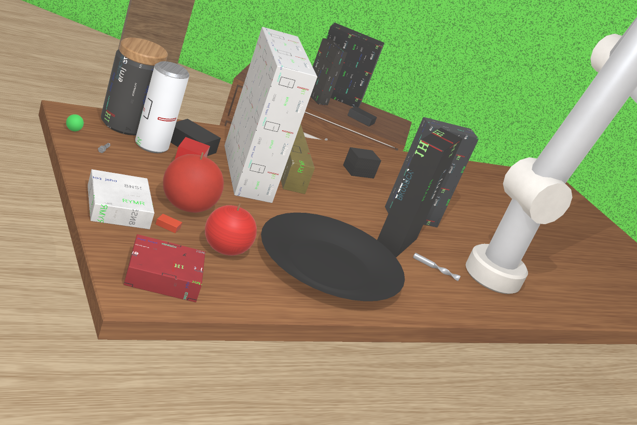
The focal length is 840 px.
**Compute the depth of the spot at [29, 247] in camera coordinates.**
2509 mm.

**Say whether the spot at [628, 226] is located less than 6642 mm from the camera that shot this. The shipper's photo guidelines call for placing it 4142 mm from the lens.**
Yes.

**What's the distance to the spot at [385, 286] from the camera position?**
1157 mm.

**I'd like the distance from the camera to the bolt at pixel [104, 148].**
1240 mm.

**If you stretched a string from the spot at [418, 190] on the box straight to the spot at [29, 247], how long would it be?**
1639 mm.

